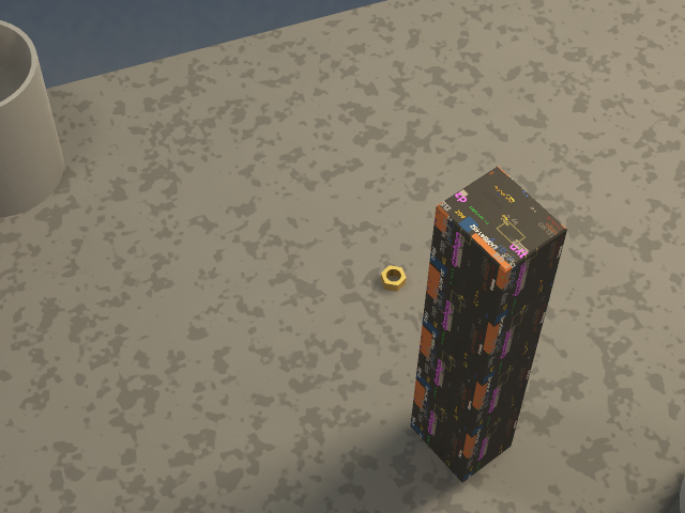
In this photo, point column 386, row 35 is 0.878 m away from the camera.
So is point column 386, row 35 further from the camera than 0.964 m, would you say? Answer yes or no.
No

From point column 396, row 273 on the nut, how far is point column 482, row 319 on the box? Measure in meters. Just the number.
0.199

